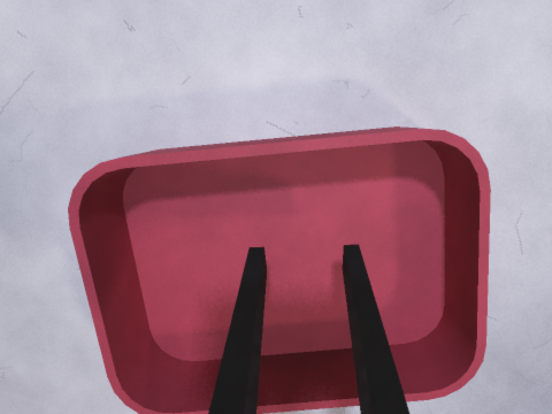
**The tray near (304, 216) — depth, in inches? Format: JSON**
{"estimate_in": 7}

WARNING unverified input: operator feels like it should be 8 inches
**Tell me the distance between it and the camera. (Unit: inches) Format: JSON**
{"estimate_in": 7}

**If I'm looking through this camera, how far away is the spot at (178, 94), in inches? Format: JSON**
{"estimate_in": 7}

